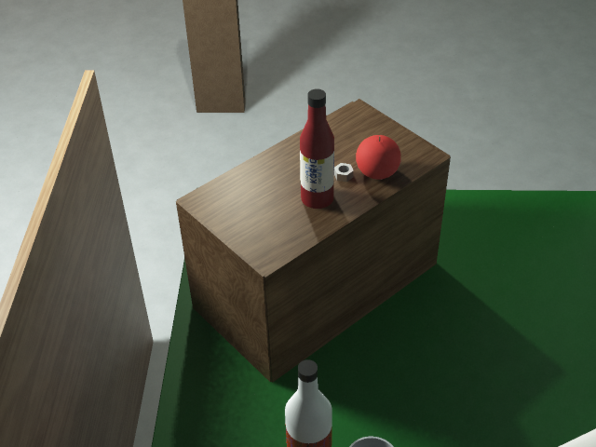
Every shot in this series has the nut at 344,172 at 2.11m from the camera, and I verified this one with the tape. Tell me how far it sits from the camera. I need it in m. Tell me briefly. The range from the camera to the nut at 344,172 is 2.11m.
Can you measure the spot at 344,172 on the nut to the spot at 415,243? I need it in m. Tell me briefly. Straight-line distance, the spot at 344,172 on the nut to the spot at 415,243: 0.33m.
